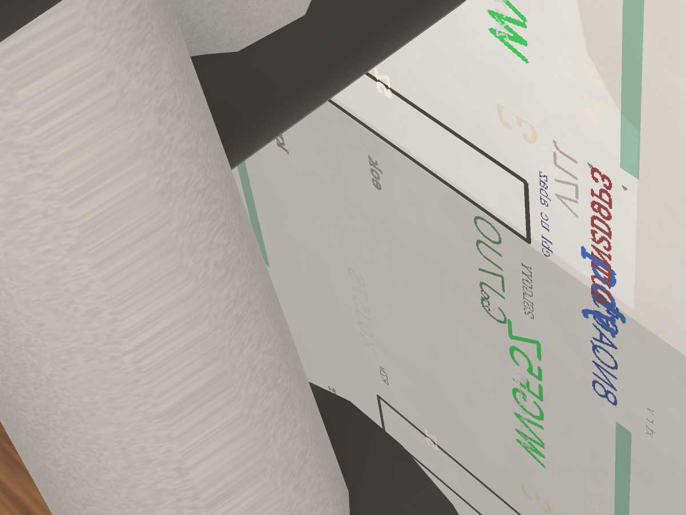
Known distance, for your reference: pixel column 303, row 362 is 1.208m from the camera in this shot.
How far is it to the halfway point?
That comes to 0.604m.
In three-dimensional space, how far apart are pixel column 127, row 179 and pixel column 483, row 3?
0.465m
